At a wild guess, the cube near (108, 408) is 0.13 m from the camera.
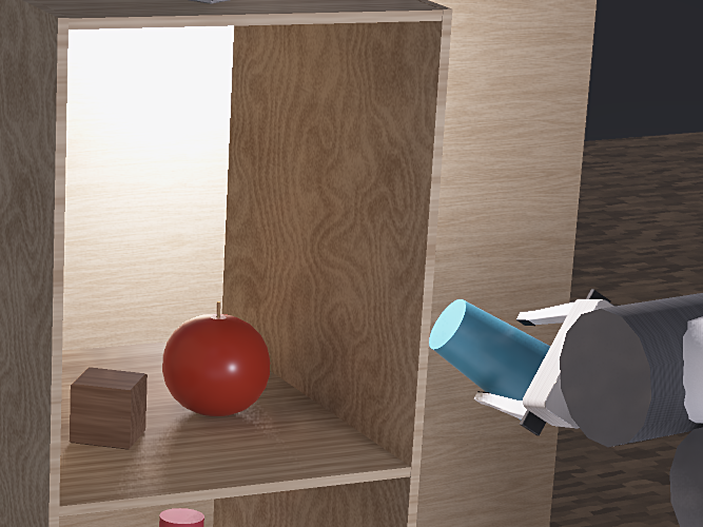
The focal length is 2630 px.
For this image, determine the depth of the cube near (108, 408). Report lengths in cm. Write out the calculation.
Actual size: about 4.9 cm
Opposite edges: (70, 404), (145, 412)
Apparent size = sqrt((145 - 70)^2 + (412 - 404)^2) = 75 px
Distance from the camera = focal length * actual size / apparent size = 2630 * 4.9 / 75 = 171.8 cm
